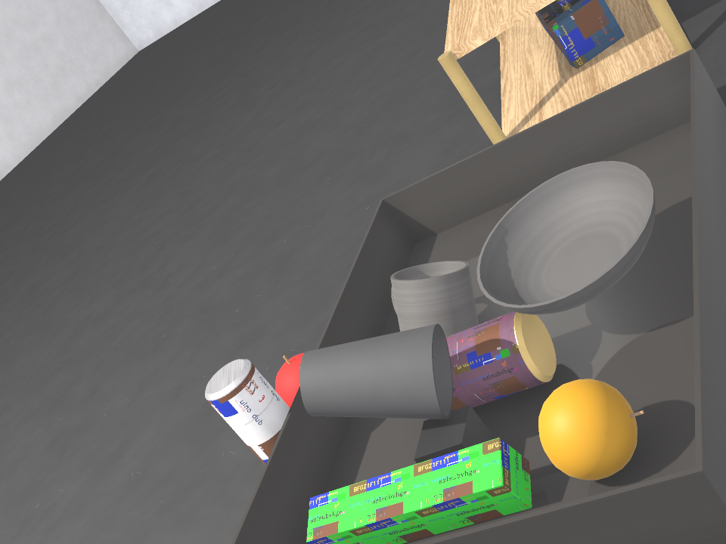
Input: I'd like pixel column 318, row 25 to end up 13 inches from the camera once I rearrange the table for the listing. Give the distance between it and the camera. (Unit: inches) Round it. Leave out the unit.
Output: 112
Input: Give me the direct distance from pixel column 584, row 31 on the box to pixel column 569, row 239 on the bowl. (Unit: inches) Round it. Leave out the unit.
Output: 21
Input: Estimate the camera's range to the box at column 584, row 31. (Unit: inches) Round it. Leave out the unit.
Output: 55
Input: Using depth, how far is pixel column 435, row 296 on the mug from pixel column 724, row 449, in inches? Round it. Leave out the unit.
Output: 14
